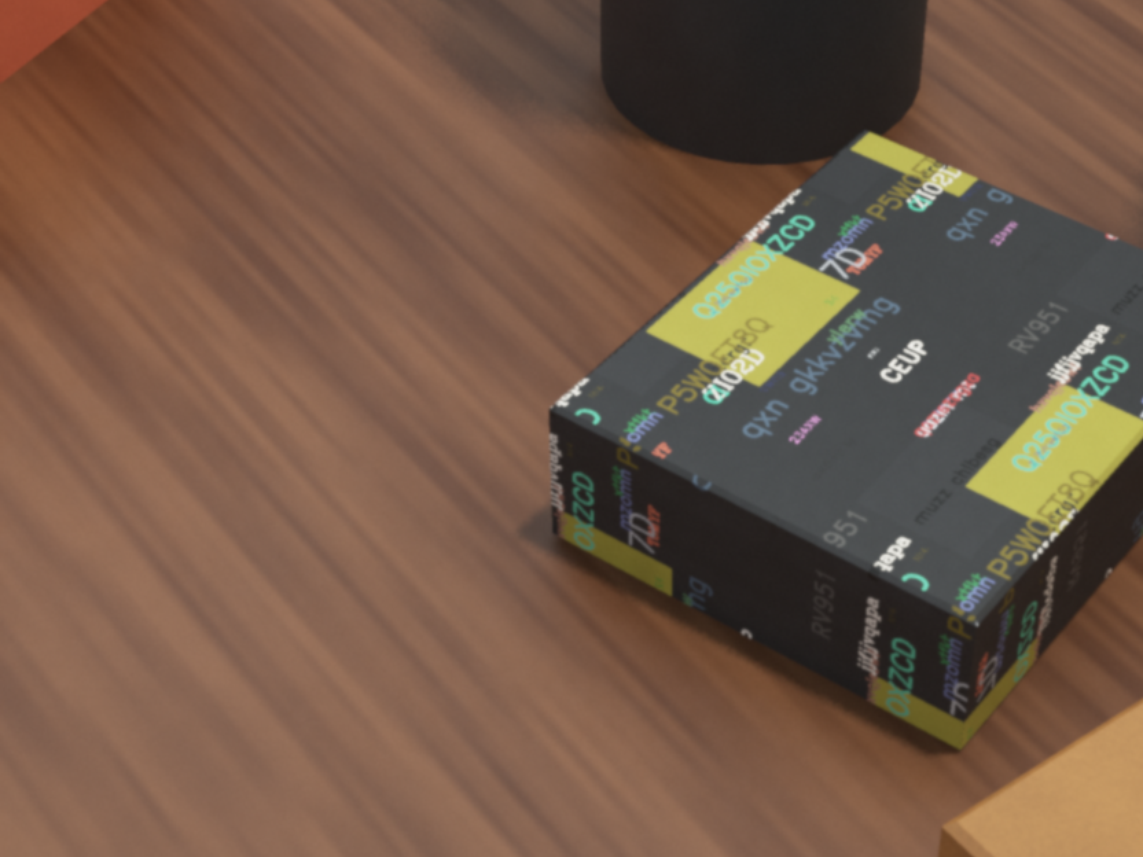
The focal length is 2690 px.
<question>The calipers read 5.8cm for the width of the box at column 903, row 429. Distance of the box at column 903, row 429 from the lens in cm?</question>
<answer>28.8cm</answer>
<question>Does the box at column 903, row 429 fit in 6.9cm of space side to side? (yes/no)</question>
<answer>yes</answer>
